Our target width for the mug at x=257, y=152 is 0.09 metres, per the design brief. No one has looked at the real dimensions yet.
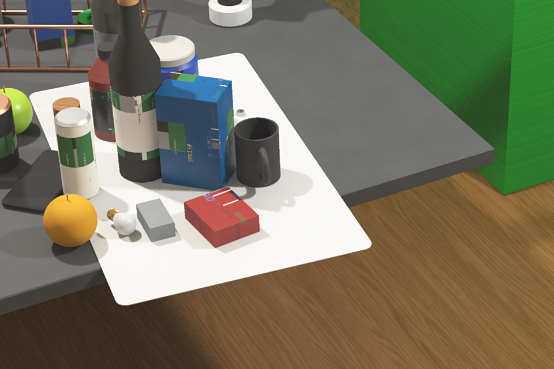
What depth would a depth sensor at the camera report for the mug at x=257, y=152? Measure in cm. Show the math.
Real span ≈ 6.4 cm
Edges: (235, 153), (279, 151)
Span in pixels = √((279 − 235)² + (153 − 151)²) = 44 px
Focal length ≈ 1570 px
Depth = focal length × real span / span in pixels = 1570 × 6.4 / 44 = 228.4 cm
